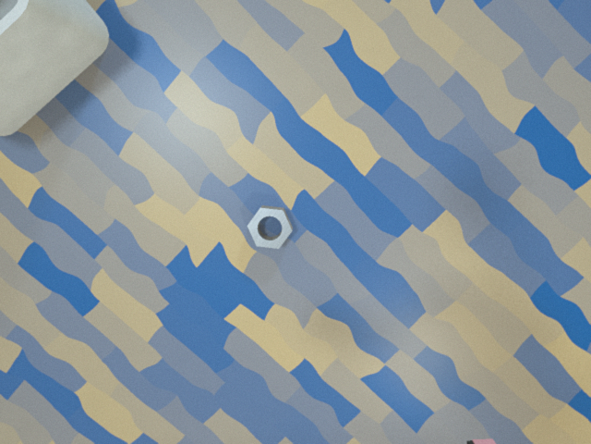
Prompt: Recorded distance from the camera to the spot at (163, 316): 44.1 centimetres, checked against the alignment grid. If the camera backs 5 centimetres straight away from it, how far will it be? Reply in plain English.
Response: That would be 49.1 centimetres.

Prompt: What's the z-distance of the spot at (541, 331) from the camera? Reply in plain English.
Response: 43.8 centimetres from the camera.

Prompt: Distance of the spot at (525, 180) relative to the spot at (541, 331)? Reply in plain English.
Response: Straight line: 14.3 centimetres.

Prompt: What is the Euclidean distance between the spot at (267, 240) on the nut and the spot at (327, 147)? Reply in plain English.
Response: I get 9.7 centimetres.

